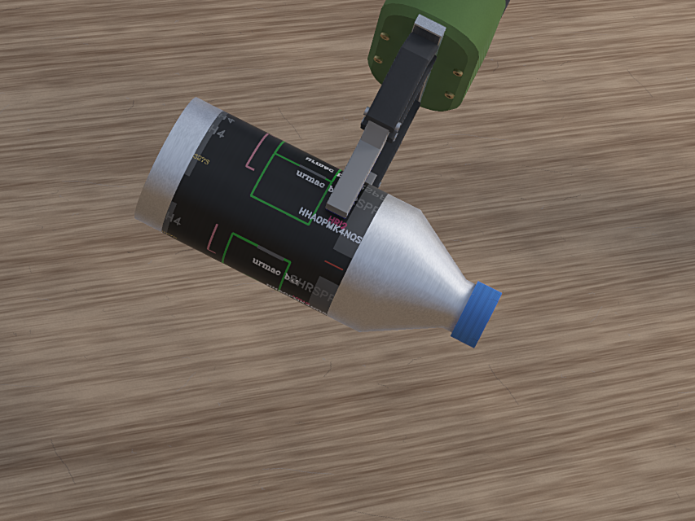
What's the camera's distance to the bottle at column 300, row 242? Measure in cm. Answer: Approx. 129 cm
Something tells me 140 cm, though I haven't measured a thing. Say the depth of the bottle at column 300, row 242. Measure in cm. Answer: Approx. 129 cm
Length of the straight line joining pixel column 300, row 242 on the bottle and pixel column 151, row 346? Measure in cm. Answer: Approx. 18 cm
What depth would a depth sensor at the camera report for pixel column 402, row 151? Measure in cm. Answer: Approx. 165 cm
